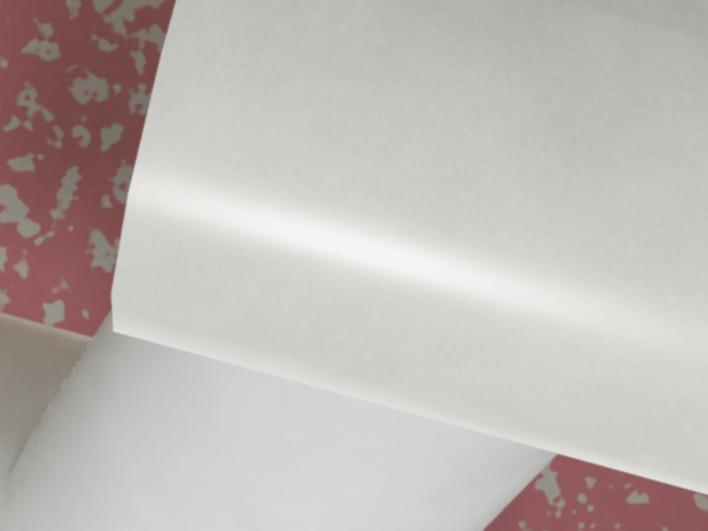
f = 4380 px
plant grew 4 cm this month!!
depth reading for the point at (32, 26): 109.7 cm
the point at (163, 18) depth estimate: 109.7 cm
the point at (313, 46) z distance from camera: 65.1 cm
